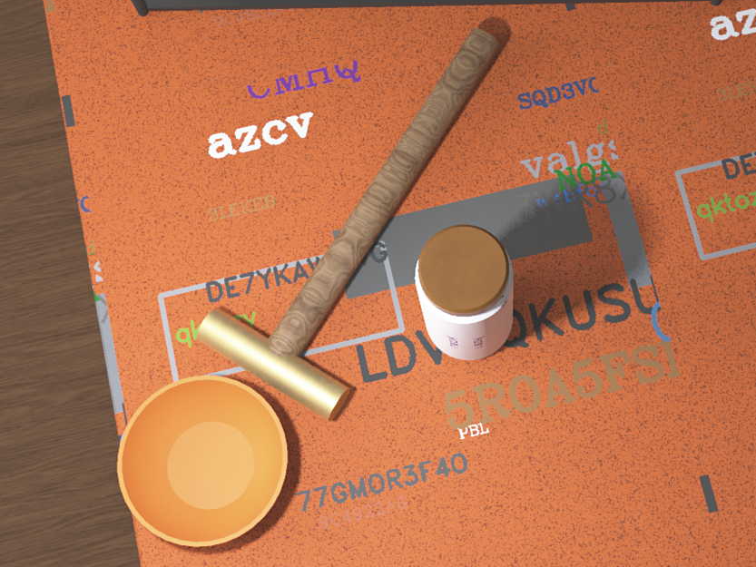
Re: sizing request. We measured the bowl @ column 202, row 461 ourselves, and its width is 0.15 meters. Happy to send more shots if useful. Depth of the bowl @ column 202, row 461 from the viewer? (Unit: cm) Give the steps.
Physical size ≈ 15.0 cm (from the question)
Endpoints: (118, 460), (286, 460)
Apparent size = 286 - 118 = 168 px
Focal length ≈ 1510 px
Depth = focal length · physical size / apparent size = 1510 · 15.0 / 168 = 134.8 cm
